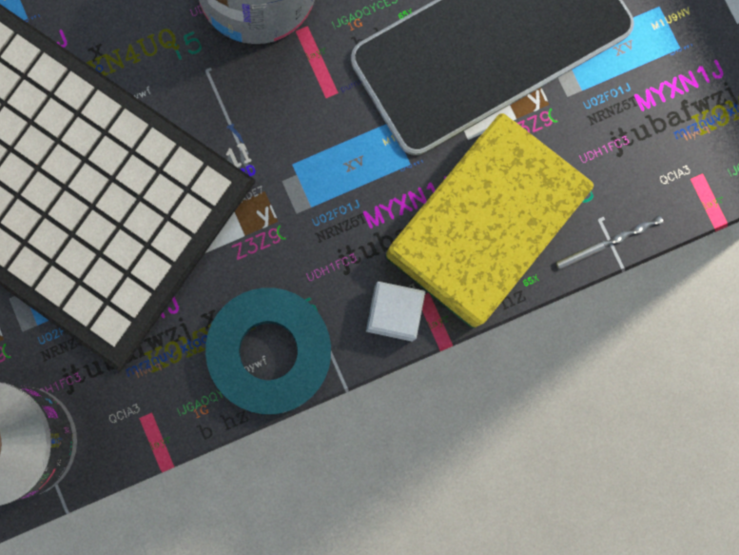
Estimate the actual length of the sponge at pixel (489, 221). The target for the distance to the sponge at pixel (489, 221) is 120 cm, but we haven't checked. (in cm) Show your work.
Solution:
Depth ≈ 75.3 cm
Edges: (429, 294), (547, 148)
Size in pixels = √((547 - 429)² + (294 - 148)²) = 188 px
Focal length ≈ 1400 px
Real size = depth · size in pixels / focal length = 75.3 · 188 / 1400 = 10.1 cm
